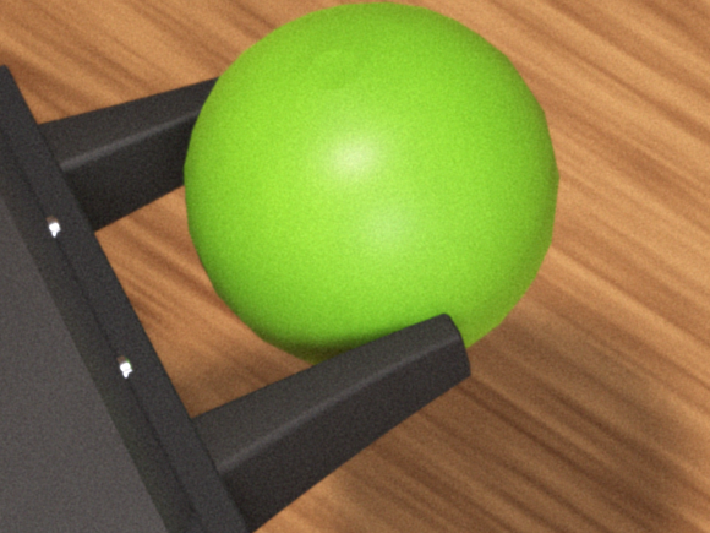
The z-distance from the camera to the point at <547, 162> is 0.484 m.
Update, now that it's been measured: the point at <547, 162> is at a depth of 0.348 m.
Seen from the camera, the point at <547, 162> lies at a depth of 0.348 m.
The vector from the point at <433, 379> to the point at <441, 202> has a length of 0.02 m.
